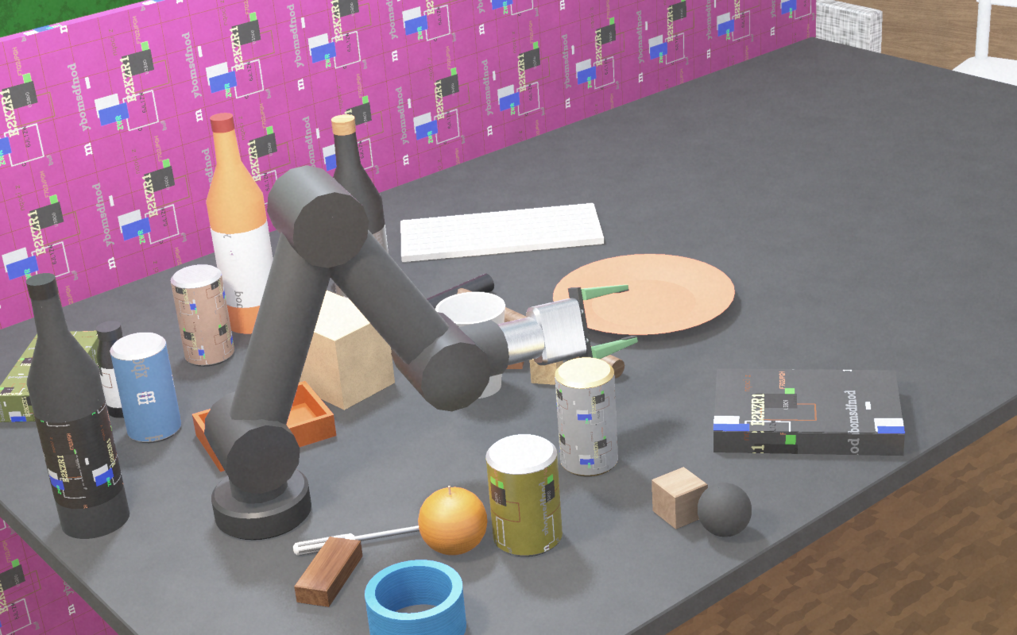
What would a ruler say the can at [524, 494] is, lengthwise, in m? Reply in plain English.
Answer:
Roughly 0.13 meters at its longest.
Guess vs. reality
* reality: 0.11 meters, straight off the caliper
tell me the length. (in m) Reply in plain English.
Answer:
It's 0.11 meters long.
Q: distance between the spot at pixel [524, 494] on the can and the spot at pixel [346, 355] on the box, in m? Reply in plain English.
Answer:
0.36 meters
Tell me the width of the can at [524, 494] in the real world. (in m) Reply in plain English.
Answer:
0.06 meters wide.
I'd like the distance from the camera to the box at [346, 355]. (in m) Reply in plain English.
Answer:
1.68 meters.
